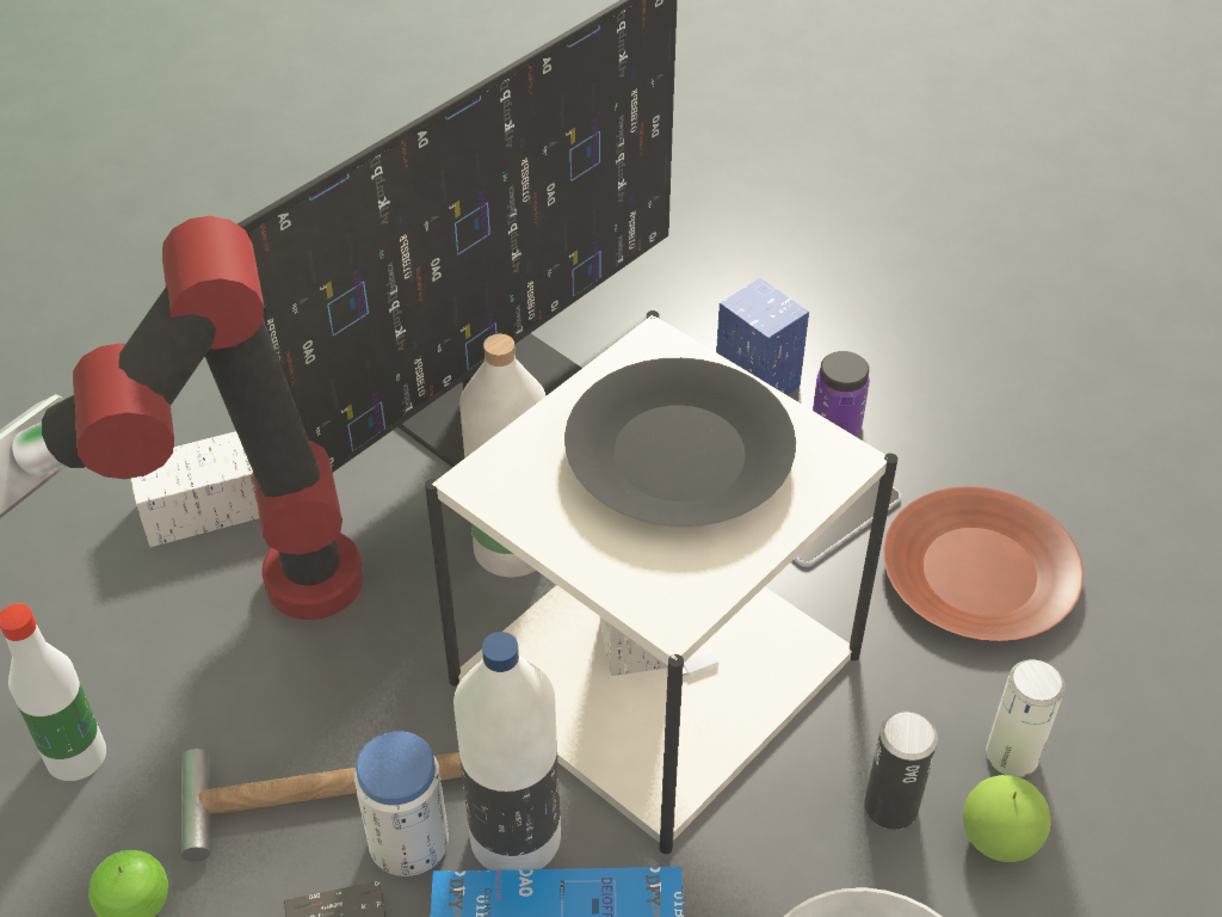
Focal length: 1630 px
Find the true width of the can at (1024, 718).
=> 0.05 m
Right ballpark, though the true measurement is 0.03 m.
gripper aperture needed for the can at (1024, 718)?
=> 0.03 m
